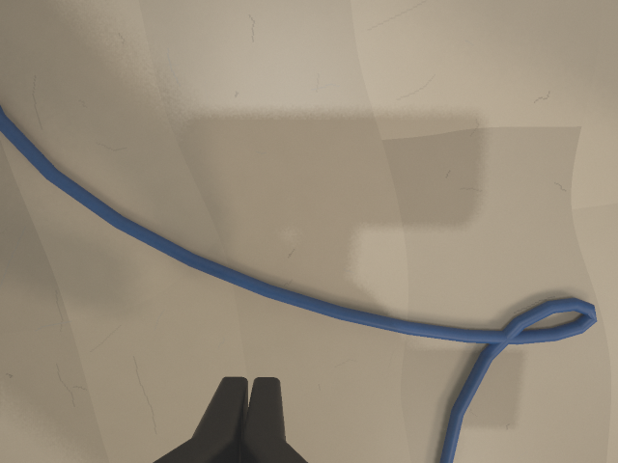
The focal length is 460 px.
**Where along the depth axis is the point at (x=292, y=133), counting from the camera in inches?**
4.6 inches

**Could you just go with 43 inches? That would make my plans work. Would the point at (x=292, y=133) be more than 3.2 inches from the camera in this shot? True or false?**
true

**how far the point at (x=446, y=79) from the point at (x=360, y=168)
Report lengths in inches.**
1.2 inches

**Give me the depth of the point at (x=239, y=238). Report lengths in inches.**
4.8 inches

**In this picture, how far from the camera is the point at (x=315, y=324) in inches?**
5 inches

